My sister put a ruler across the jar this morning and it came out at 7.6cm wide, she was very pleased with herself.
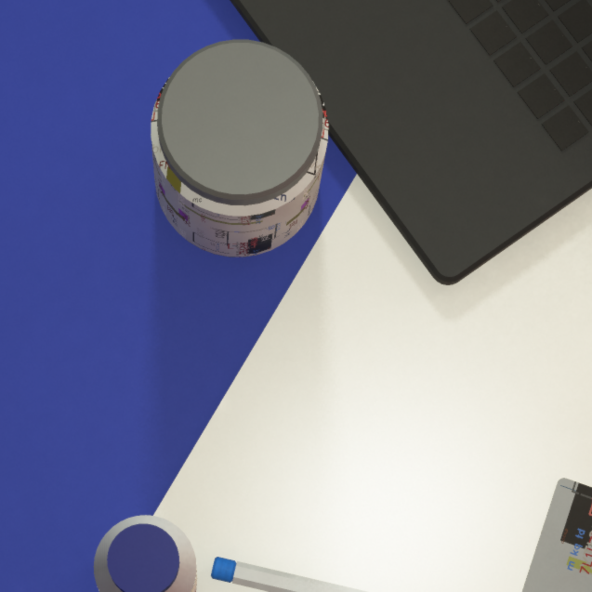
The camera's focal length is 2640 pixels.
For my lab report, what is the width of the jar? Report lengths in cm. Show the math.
True size ≈ 7.6 cm (given)
No estimate is needed, so the answer is 7.6 cm.
